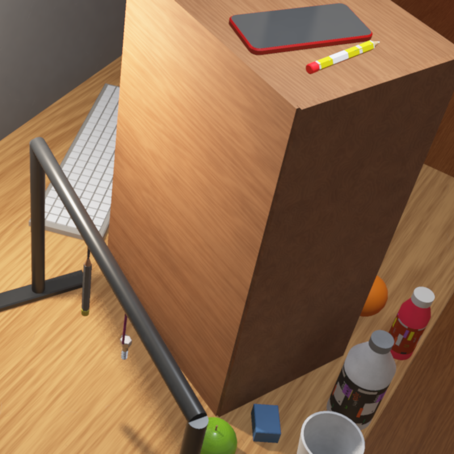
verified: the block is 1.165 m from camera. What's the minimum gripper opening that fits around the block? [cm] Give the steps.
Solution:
Distance ≈ 116.5 cm (given)
Opposite edges: (251, 423), (280, 423)
Apparent size = 280 − 251 = 29 px
Focal length ≈ 840 px
Actual size = distance × apparent size ÷ focal length = 116.5 × 29 ÷ 840 = 4.0 cm
